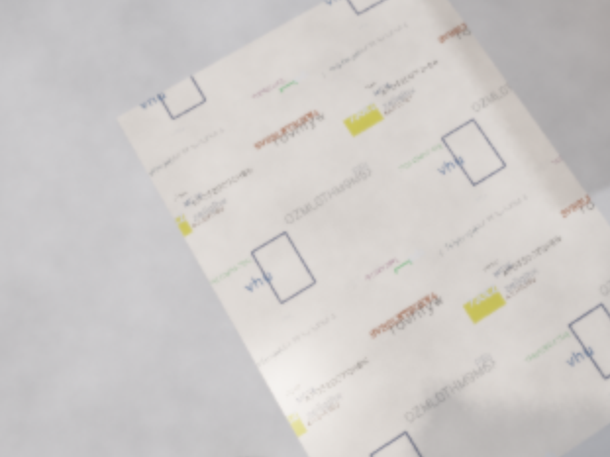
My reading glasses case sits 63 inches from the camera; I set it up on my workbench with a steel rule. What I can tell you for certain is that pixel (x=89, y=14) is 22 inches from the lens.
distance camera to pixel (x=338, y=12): 21 inches
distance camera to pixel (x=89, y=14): 22 inches
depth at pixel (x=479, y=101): 20 inches
